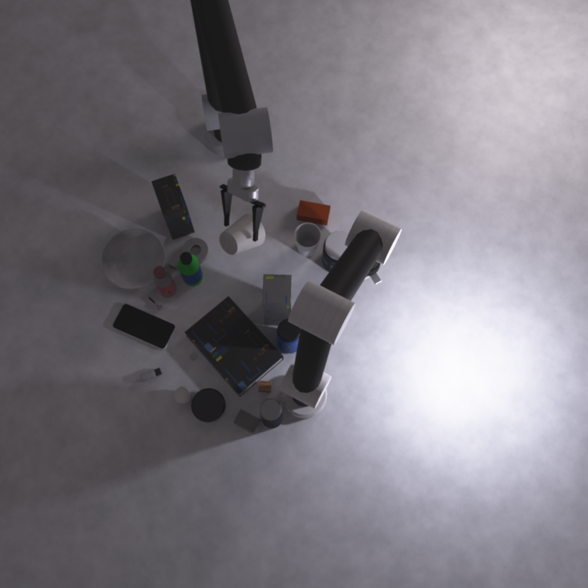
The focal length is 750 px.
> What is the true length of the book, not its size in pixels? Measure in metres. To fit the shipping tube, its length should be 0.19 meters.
0.22
